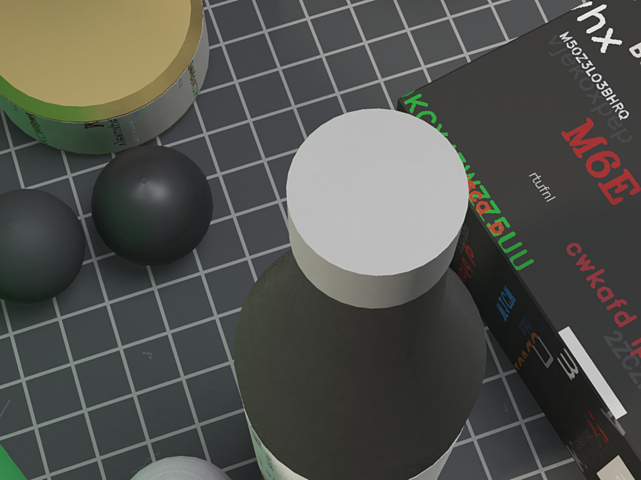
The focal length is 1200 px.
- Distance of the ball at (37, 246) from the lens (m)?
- 0.4 m.
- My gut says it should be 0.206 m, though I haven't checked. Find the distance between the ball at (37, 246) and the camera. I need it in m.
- 0.4 m.
